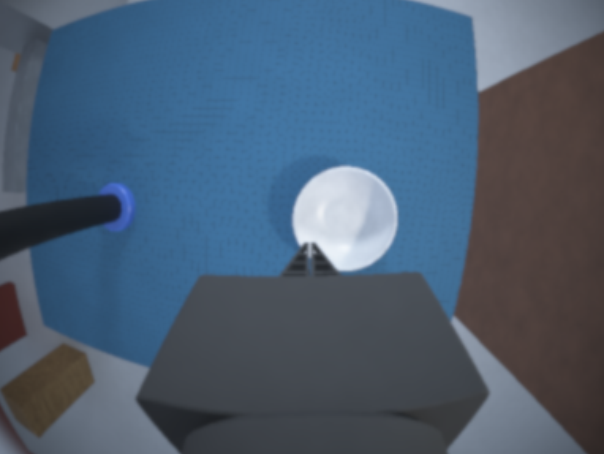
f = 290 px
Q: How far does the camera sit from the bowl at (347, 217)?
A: It's 457 mm away.
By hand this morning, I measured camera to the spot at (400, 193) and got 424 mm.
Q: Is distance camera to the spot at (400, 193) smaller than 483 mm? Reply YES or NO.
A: YES
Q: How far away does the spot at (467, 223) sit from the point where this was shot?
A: The camera is 427 mm from the spot at (467, 223).
